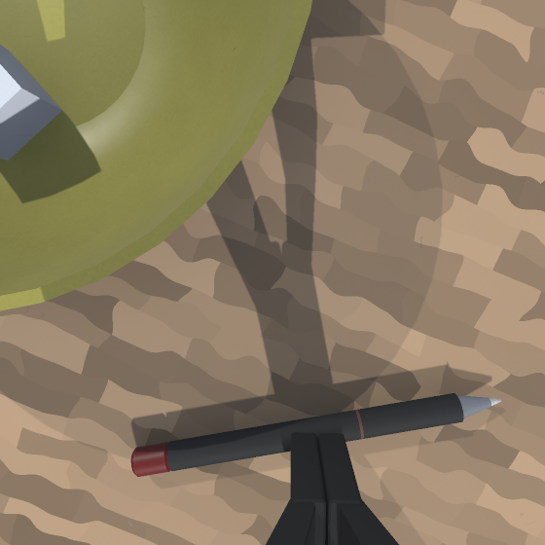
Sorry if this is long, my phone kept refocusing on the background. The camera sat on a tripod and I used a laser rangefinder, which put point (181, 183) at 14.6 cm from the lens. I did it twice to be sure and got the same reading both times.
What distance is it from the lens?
14.6 cm.

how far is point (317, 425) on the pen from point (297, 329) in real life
4.3 cm.

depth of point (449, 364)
20.7 cm.

